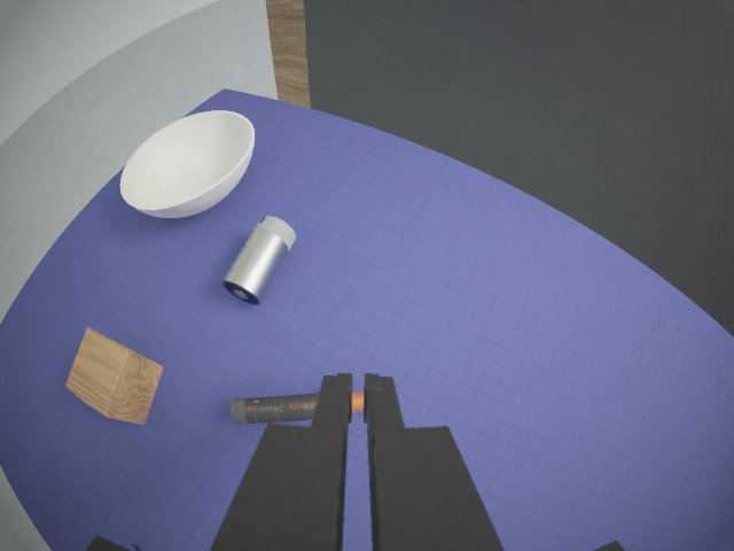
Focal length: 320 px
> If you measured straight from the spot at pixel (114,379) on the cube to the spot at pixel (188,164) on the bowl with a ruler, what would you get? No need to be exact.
10 inches.
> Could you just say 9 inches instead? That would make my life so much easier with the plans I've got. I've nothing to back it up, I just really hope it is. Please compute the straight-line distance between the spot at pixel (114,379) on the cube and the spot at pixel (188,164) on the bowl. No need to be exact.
10 inches.
